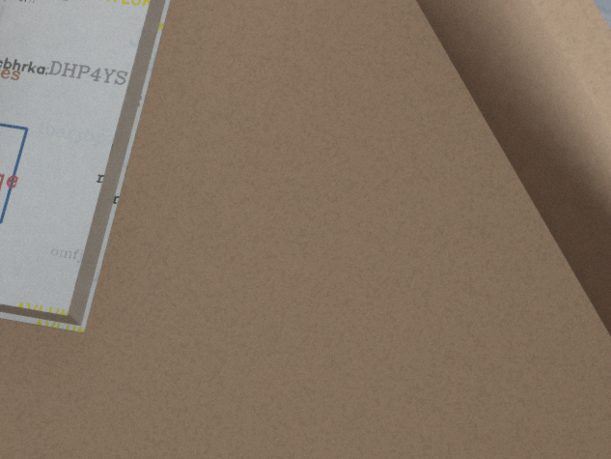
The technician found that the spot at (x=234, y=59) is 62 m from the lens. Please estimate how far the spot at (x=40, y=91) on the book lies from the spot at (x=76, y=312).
7.5 cm

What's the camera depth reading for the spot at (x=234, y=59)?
That 62 m doesn't fit this picture. I'd estimate 62.4 cm.

